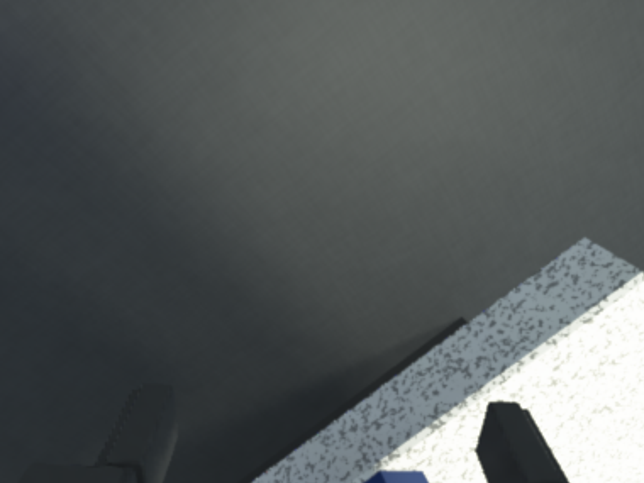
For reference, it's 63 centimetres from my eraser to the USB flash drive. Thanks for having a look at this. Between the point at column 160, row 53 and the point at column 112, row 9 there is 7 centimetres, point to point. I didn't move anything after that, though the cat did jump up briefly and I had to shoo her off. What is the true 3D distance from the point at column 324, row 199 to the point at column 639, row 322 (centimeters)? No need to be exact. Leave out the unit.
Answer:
63
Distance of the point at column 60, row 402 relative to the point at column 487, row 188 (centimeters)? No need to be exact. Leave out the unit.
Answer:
82
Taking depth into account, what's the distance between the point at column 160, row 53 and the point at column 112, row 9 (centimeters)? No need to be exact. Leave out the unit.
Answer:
7
